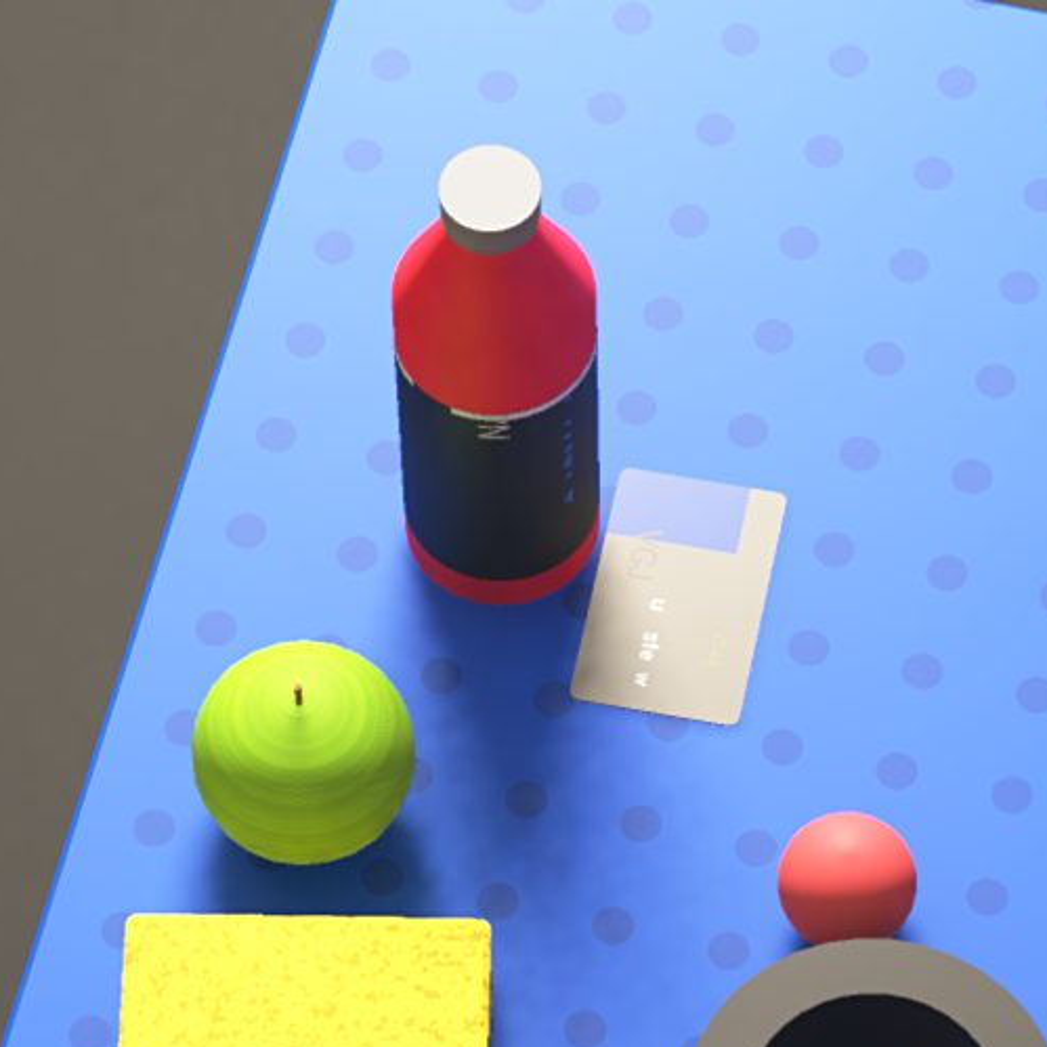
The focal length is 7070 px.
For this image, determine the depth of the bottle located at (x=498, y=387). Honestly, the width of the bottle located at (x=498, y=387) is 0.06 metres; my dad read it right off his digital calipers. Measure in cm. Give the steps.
Physical size: about 6.0 cm (given)
Edges: (397, 379), (596, 370)
Apparent size = sqrt((596 - 397)^2 + (379 - 370)^2) = 199 px
Depth = focal length * physical size / apparent size = 7070 * 6.0 / 199 = 213.2 cm
